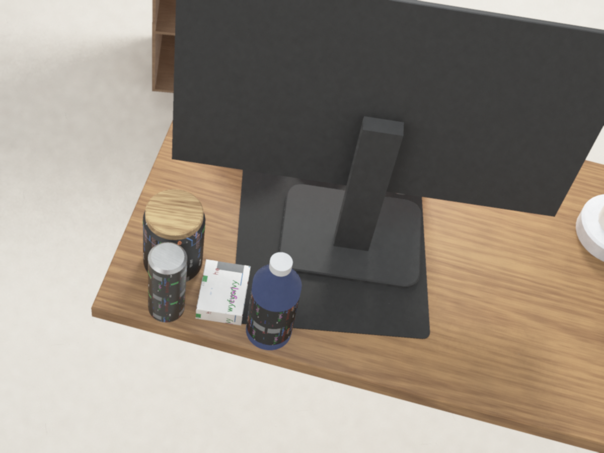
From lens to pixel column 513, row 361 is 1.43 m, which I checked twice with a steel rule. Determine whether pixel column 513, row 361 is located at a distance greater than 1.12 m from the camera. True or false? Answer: true
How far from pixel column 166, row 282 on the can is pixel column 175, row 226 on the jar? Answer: ~0.08 m
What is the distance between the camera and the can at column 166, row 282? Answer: ~1.31 m
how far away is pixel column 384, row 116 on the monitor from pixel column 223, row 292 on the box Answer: ~0.34 m
